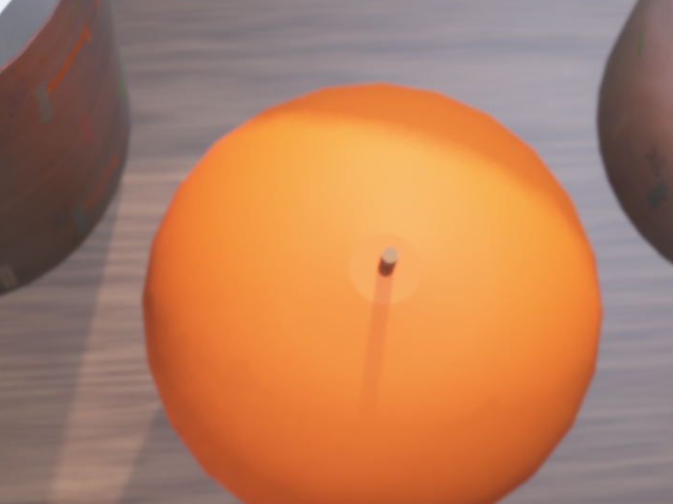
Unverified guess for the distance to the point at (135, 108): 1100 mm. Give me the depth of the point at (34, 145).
319 mm
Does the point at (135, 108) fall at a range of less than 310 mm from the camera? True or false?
false
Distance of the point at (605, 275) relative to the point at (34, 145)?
124 mm
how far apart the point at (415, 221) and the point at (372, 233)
7 mm
